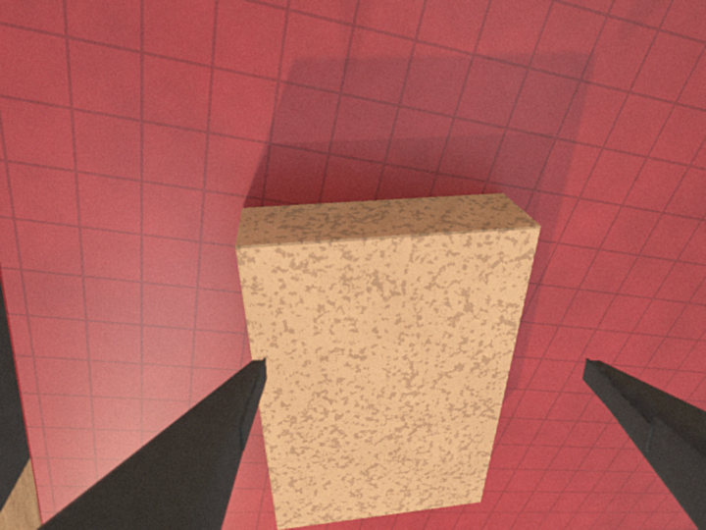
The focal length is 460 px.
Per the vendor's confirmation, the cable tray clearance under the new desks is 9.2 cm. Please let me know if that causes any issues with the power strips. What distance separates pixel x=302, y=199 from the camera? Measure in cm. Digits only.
20.7
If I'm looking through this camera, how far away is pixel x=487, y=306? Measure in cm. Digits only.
20.2
